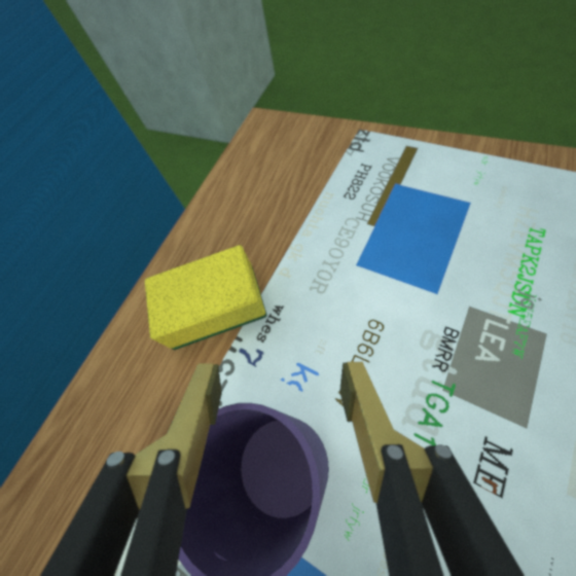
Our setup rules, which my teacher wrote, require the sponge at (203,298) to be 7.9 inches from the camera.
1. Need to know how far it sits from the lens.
9.9 inches
